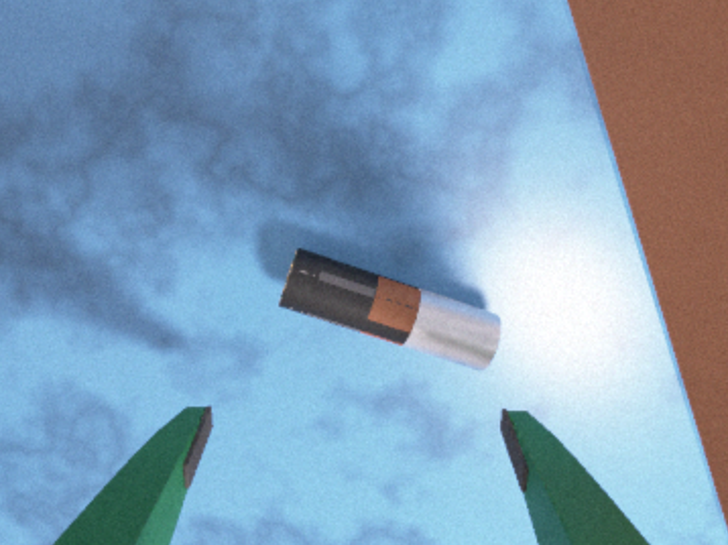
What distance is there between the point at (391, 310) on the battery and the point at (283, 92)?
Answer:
From the point at (391, 310) on the battery to the point at (283, 92) it is 2.7 inches.
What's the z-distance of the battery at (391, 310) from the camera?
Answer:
Along the camera's viewing axis, the battery at (391, 310) is 6.8 inches out.
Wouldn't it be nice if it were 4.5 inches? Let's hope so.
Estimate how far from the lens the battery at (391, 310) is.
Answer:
Relative to the camera, the battery at (391, 310) sits at a depth of 6.8 inches.
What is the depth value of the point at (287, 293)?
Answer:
Measured from the camera, the point at (287, 293) is 6.7 inches away.
